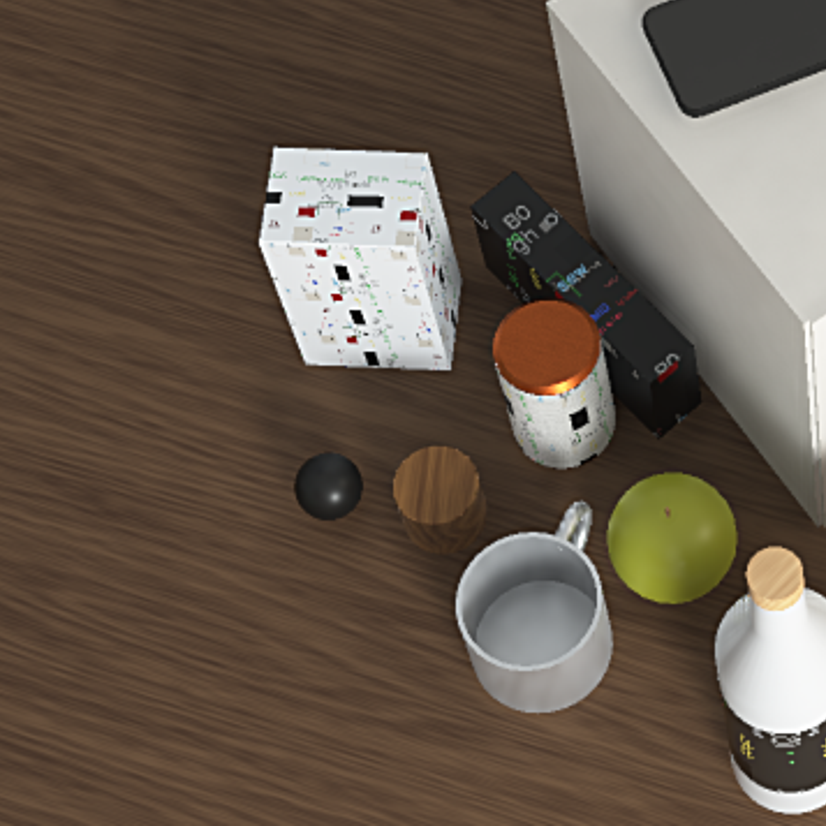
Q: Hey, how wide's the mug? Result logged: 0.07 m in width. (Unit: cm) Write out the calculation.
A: Real size ~ 7.0 cm (as stated)
Answer: 7.0 cm
